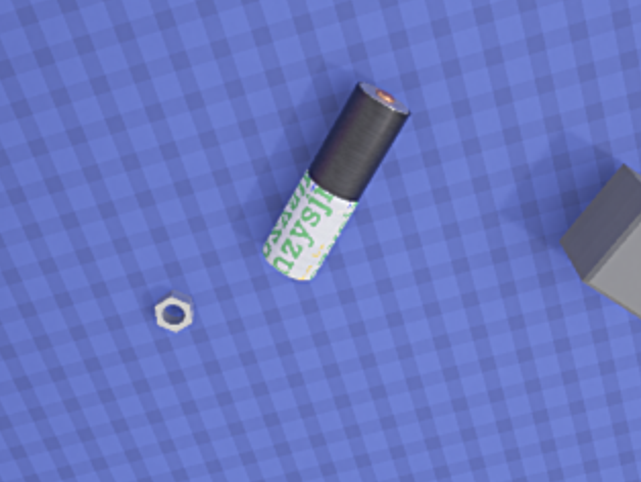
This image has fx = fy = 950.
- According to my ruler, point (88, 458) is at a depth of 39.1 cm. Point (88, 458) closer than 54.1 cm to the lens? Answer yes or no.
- yes
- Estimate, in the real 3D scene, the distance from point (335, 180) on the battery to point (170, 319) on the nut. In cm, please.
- around 9 cm
